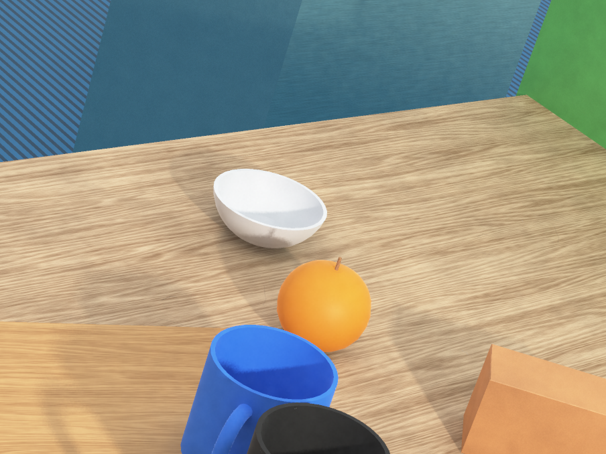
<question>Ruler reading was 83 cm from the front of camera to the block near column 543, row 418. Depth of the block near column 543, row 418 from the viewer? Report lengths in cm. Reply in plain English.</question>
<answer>It's 83 cm.</answer>
